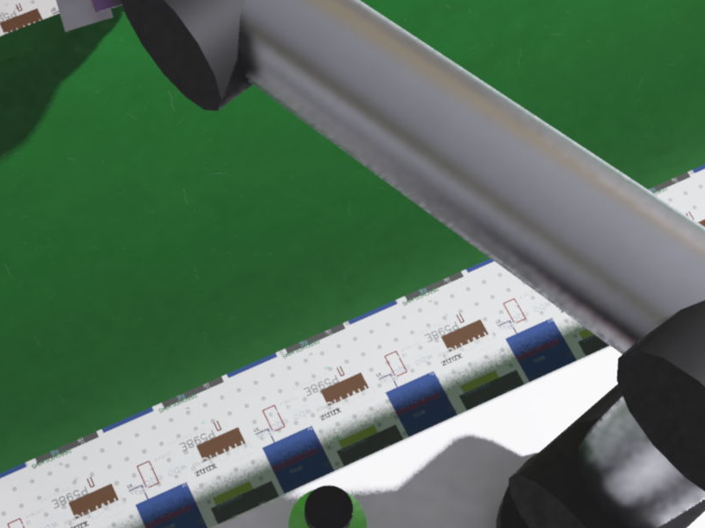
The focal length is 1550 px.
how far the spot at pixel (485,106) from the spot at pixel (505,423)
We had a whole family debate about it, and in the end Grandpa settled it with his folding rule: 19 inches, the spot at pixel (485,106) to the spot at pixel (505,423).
19 inches

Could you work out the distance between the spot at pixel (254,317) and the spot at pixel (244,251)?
8.9 inches

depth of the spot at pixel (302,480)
87.5 inches

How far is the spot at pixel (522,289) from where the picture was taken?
92.9 inches

